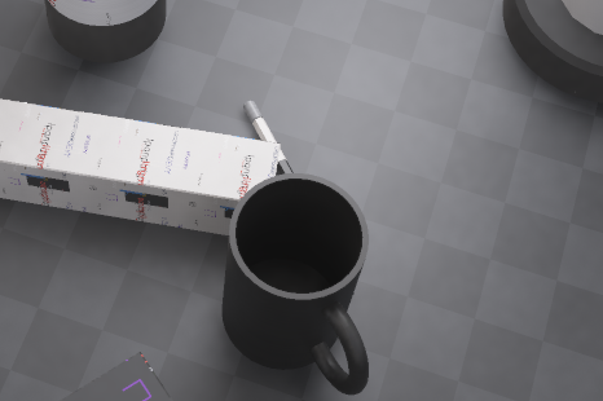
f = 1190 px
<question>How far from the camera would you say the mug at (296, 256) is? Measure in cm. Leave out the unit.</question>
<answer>67.7</answer>
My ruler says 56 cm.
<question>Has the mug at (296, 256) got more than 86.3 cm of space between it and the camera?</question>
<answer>No.</answer>
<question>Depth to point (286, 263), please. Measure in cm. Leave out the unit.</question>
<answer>56.3</answer>
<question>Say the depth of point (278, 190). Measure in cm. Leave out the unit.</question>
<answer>49.9</answer>
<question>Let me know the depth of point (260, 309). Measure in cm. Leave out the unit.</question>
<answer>48.7</answer>
